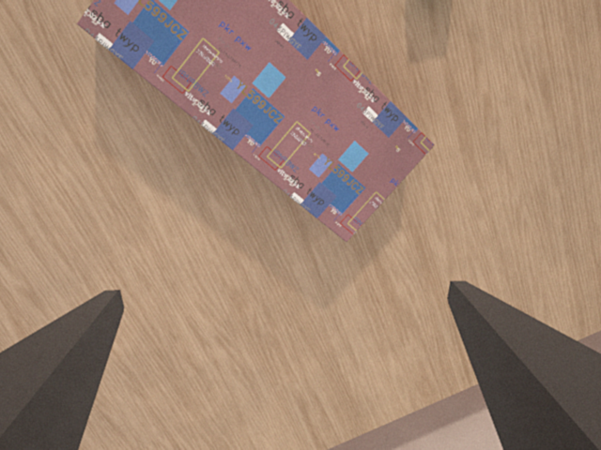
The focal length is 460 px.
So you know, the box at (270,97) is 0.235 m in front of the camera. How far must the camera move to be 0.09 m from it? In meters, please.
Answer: 0.145 m
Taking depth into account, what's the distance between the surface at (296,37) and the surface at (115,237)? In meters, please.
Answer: about 0.158 m
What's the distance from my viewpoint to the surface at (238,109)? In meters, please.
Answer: about 0.234 m
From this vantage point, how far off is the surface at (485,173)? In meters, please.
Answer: about 0.31 m
